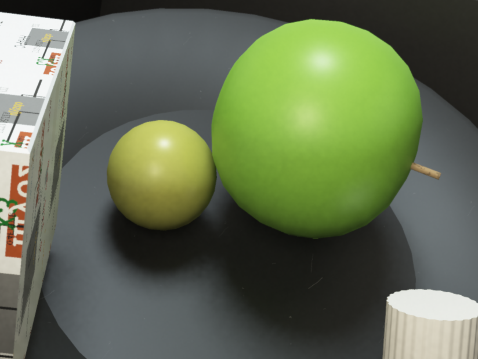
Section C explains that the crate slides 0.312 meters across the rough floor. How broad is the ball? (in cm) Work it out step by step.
Distance ≈ 35.1 cm
Edges: (109, 190), (212, 161)
Apparent size = √((212 - 109)² + (190 - 161)²) = 107 px
Focal length ≈ 990 px
True size = distance × apparent size / focal length = 35.1 × 107 / 990 = 3.8 cm
